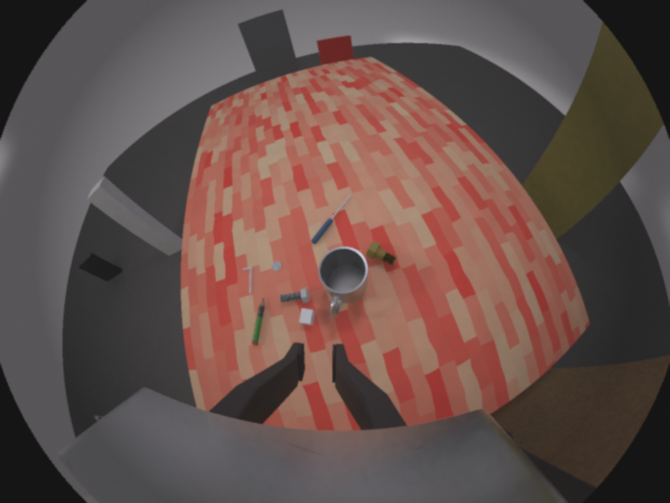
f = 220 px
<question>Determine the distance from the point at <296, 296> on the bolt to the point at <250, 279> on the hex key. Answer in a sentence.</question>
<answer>A straight line from the point at <296, 296> on the bolt to the point at <250, 279> on the hex key would be 11.9cm long.</answer>
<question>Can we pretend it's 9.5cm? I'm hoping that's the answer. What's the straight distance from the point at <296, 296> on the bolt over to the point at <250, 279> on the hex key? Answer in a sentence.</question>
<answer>Measured in 3D, the distance from the point at <296, 296> on the bolt to the point at <250, 279> on the hex key is 11.9cm.</answer>
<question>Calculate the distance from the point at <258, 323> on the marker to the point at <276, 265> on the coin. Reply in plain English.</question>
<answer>Straight-line distance, the point at <258, 323> on the marker to the point at <276, 265> on the coin: 12.7cm.</answer>
